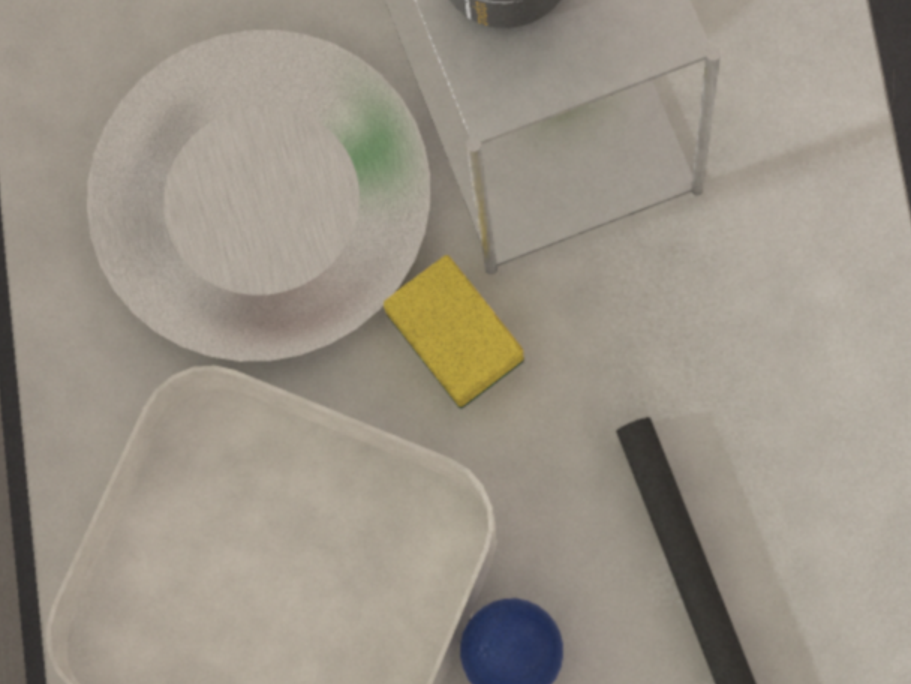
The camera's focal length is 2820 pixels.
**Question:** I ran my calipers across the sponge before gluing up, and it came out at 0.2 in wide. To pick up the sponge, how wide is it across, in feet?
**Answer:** It looks closer to 0.2 ft, so I'd double-check that 0.2 in.

